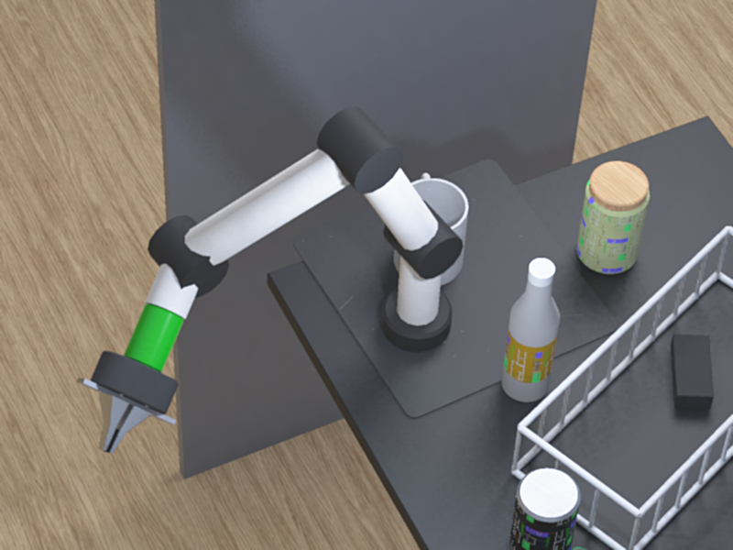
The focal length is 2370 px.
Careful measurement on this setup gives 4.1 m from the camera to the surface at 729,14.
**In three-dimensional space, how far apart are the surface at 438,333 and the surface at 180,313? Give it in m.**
0.32

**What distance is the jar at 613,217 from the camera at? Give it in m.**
2.63

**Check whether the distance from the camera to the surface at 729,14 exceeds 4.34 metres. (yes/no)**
No

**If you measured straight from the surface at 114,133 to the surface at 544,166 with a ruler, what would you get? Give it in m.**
0.89

